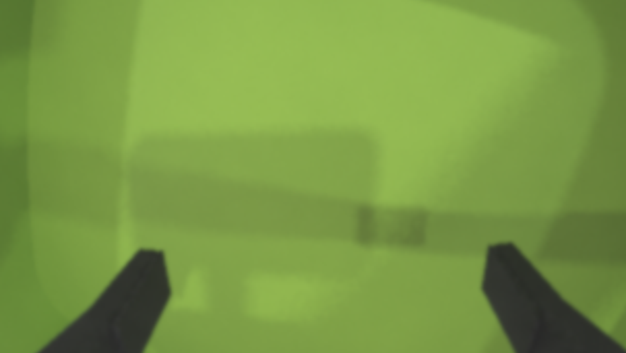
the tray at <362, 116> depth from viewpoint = 4.6 in
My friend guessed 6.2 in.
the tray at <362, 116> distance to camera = 4.6 in
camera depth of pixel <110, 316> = 3 in
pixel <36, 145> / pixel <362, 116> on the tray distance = 4.9 in
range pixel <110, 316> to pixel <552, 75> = 4.5 in
